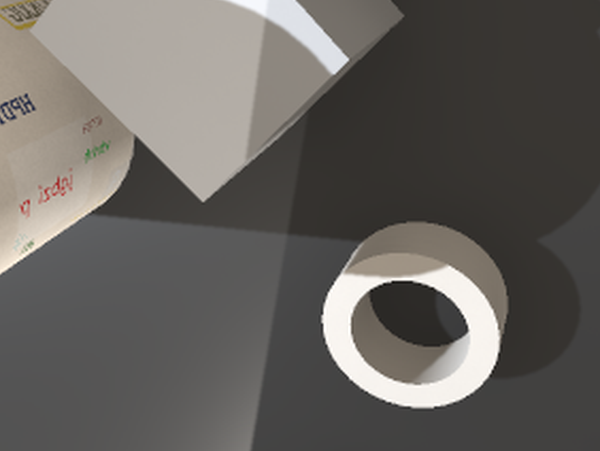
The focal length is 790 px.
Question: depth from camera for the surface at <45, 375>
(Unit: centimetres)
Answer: ~28 cm

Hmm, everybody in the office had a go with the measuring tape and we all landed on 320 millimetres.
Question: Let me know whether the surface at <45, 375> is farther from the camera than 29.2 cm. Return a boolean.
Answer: True

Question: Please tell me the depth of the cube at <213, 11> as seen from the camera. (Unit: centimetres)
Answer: ~17.8 cm

